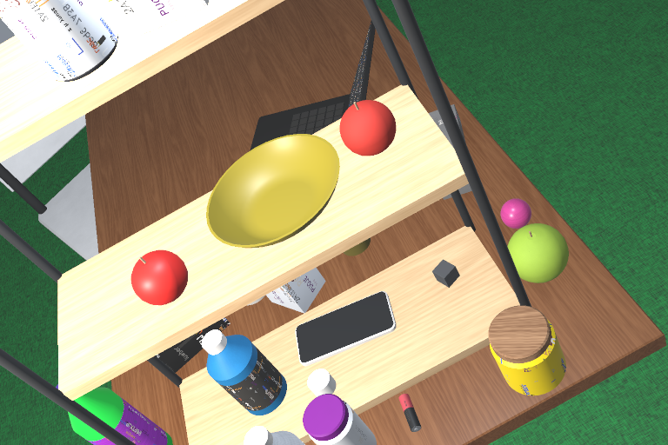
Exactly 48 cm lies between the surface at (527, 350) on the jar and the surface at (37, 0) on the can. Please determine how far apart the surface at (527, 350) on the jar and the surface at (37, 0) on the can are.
48 cm.

